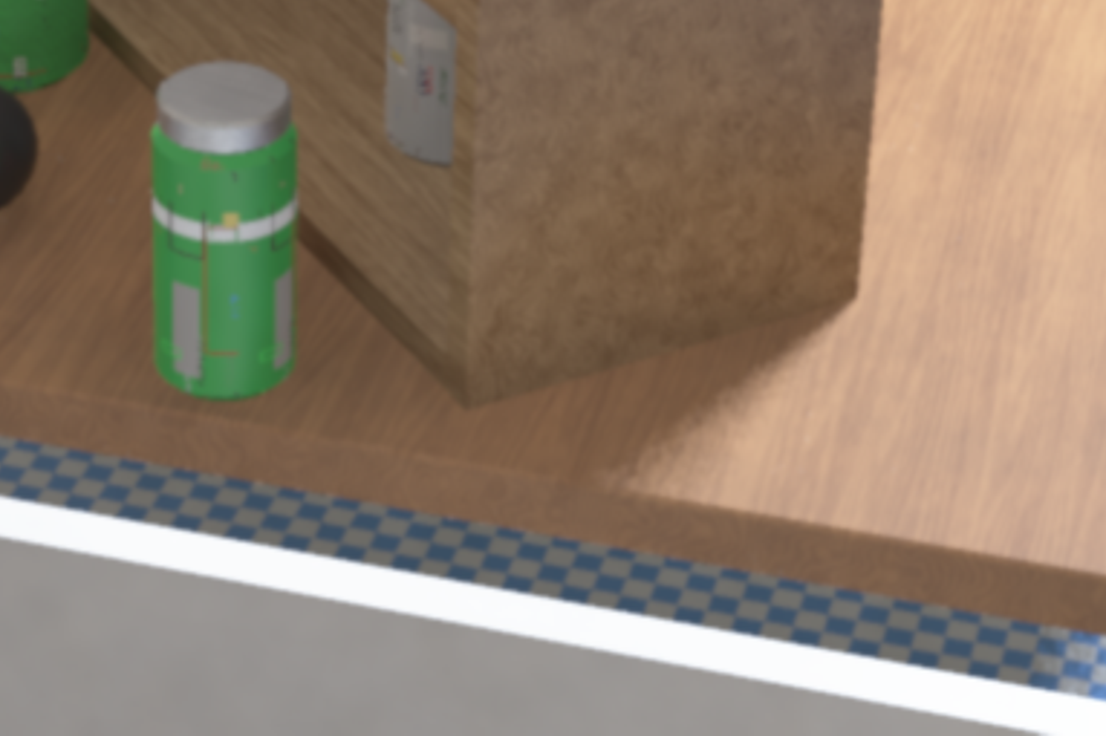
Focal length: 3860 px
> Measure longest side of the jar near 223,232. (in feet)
0.5
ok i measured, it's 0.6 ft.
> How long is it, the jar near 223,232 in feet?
0.6
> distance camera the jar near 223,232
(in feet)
6.7
